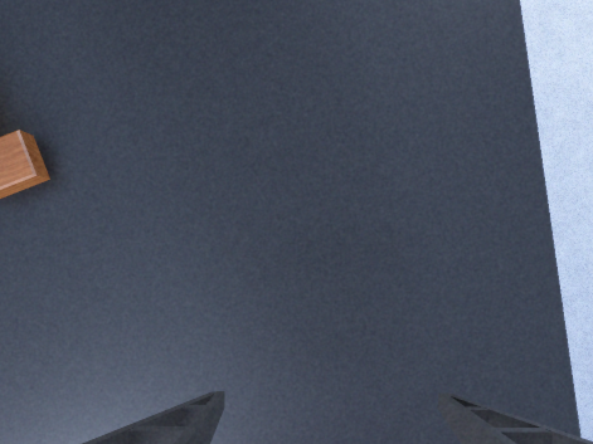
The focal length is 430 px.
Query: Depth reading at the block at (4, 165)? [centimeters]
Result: Looks like 24.1 centimeters.
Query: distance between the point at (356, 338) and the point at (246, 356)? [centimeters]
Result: roughly 6.4 centimeters
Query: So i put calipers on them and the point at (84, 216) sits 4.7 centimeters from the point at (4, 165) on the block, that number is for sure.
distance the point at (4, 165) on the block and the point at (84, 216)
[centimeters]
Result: Straight line: 4.7 centimeters.
